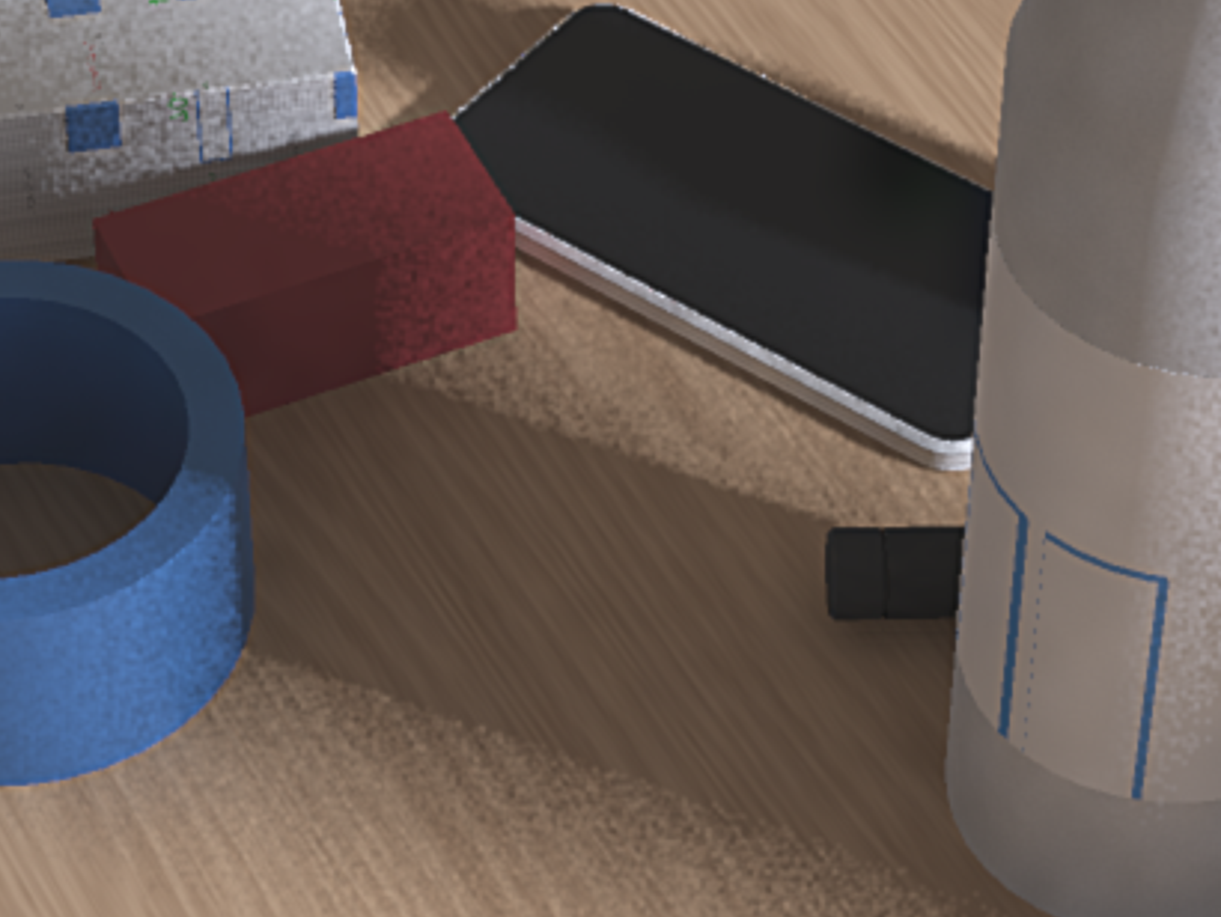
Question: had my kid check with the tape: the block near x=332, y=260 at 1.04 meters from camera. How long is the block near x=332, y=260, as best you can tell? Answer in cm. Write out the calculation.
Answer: Distance = 104.0 cm (from the question)
Endpoints: (185, 313), (509, 212)
Span in pixels = √((509 − 185)² + (313 − 212)²) = 339 px
Focal length ≈ 5090 px
Actual span = distance × span in pixels / focal length = 104.0 × 339 / 5090 = 6.9 cm
